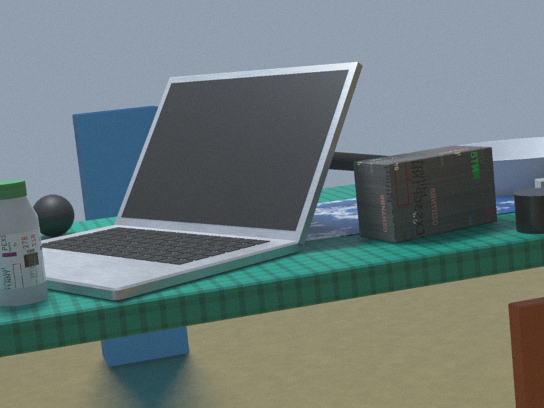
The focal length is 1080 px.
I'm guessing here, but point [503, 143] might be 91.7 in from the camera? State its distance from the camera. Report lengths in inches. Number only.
57.1
